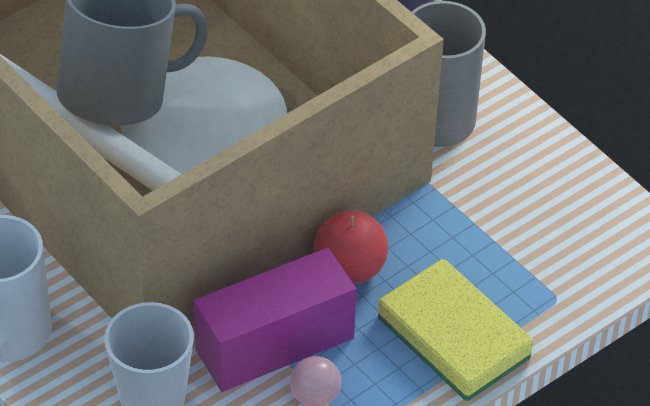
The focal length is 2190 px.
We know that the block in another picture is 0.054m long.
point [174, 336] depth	1.67m
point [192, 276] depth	1.71m
